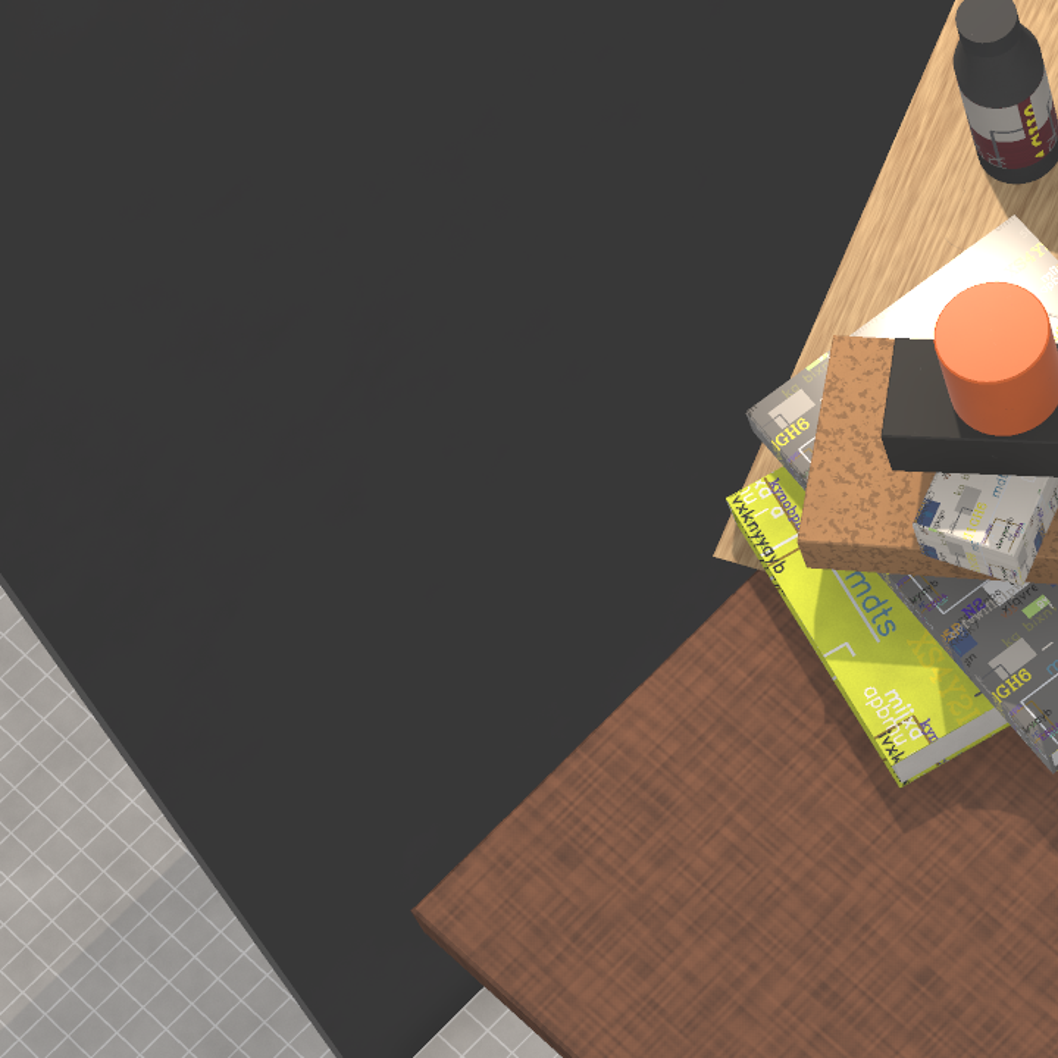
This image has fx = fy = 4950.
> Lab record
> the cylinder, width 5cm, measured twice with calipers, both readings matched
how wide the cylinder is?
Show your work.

Actual size ≈ 5.0 cm, as given
Answer: 5.0 cm
